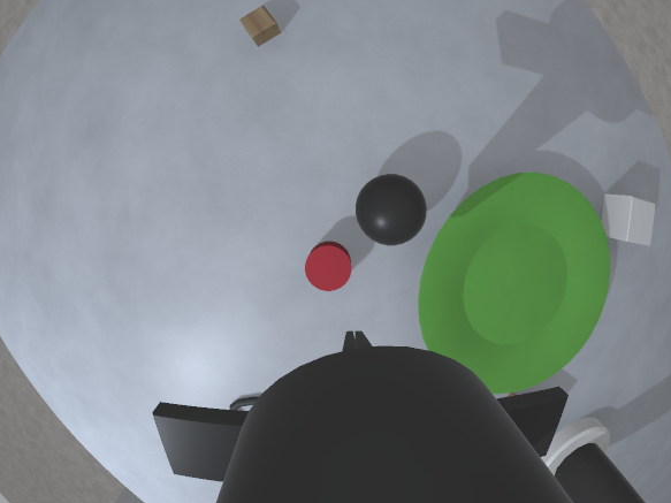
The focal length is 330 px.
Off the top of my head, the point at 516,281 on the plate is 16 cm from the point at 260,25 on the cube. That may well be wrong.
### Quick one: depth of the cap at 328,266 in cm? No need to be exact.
19 cm

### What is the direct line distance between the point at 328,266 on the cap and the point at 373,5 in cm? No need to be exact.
17 cm

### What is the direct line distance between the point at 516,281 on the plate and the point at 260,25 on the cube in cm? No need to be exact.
23 cm

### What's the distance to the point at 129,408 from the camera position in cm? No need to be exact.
24 cm

